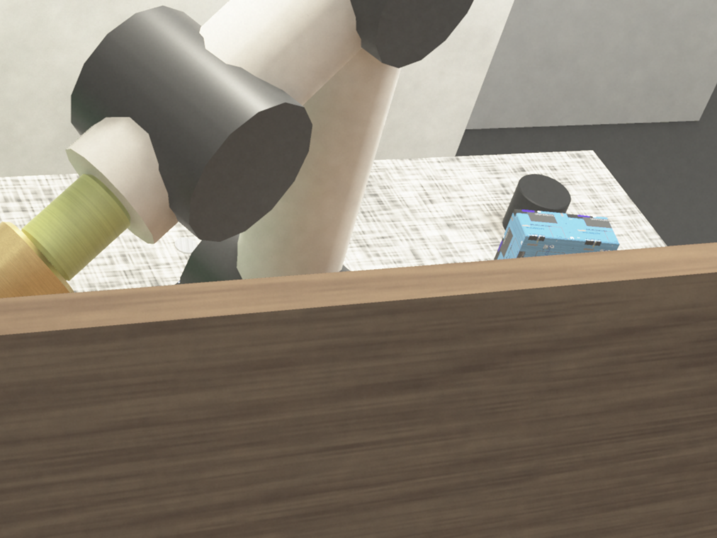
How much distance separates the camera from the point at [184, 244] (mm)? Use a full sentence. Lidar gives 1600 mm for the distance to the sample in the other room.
The range from the camera to the point at [184, 244] is 1671 mm.
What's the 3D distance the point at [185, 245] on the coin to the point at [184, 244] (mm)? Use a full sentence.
Taking depth into account, the point at [185, 245] on the coin and the point at [184, 244] are 2 mm apart.
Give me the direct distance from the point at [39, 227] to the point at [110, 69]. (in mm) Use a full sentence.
The segment joining the point at [39, 227] and the point at [110, 69] has a length of 106 mm.
